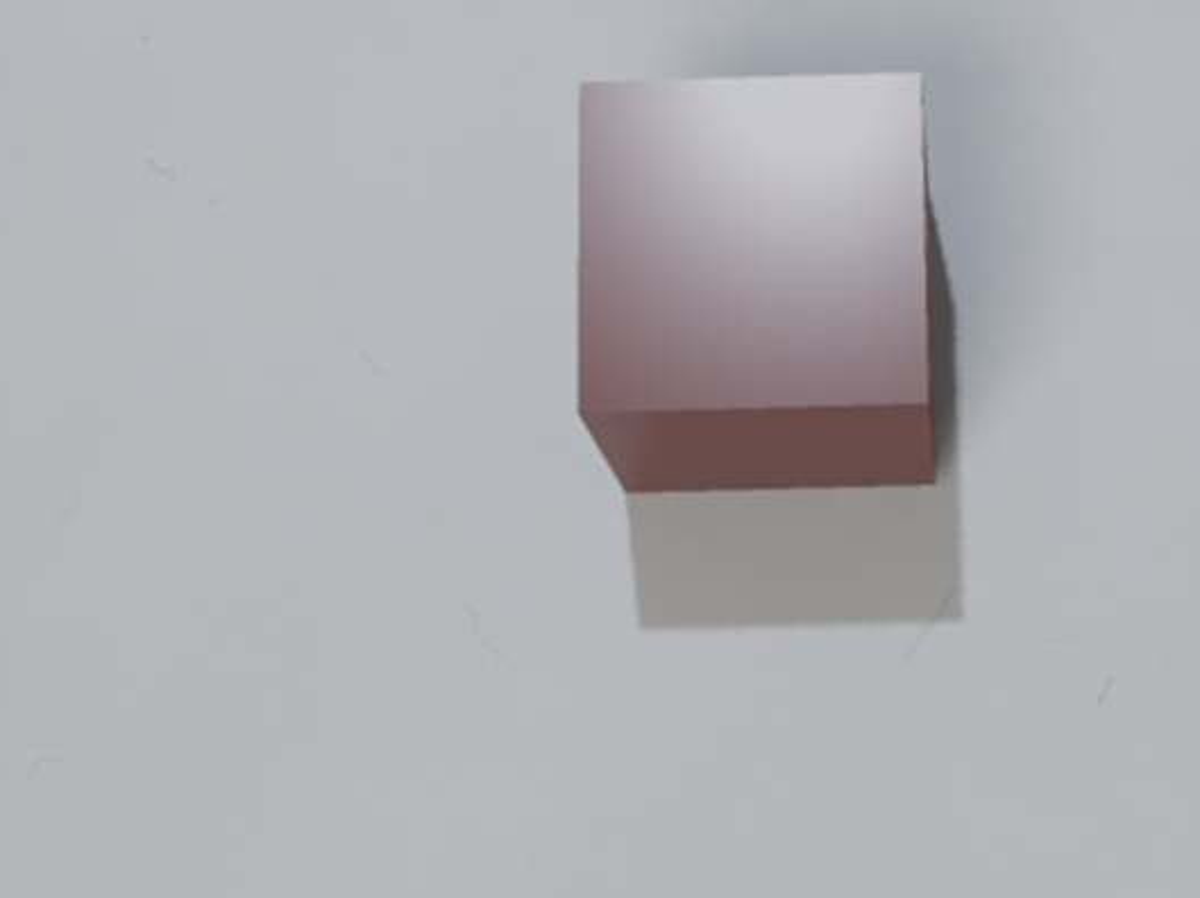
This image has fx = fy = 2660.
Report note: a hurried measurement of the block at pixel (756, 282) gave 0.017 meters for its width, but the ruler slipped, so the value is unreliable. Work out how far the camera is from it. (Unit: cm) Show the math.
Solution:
Real span ≈ 3.6 cm
Endpoints: (578, 288), (930, 279)
Apparent span = √((930 - 578)² + (288 - 279)²) = 352 px
Distance from the camera = focal length × real span / apparent span = 2660 × 3.6 / 352 = 27.2 cm
